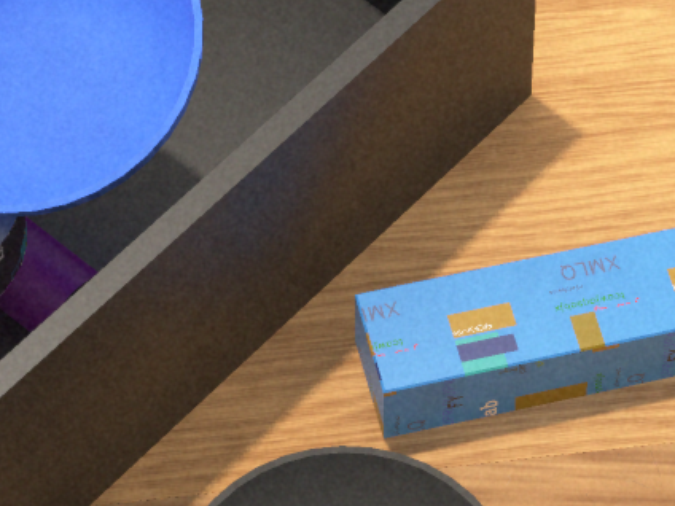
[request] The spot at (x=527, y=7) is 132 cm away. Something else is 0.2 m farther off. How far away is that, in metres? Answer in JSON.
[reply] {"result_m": 1.52}
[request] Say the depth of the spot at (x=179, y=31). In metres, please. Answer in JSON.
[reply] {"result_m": 1.27}
